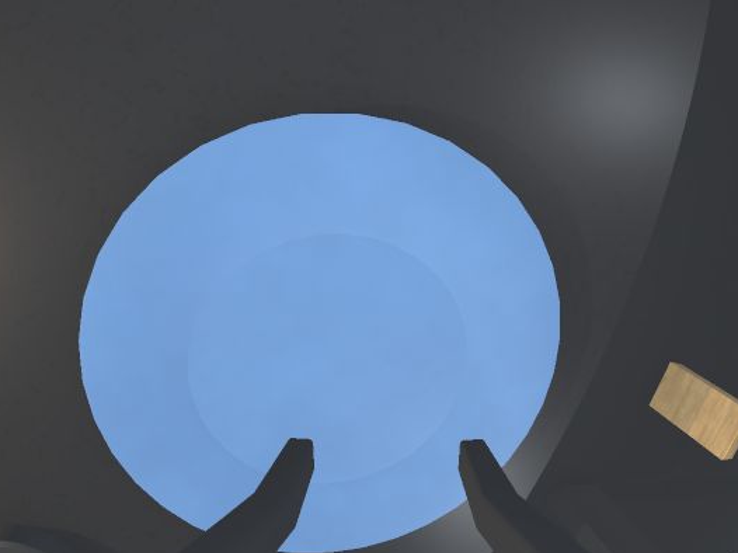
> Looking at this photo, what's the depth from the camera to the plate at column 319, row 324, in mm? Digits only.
215
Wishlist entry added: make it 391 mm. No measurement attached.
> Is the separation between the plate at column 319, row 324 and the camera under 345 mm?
Yep
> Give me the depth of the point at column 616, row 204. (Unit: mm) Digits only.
238
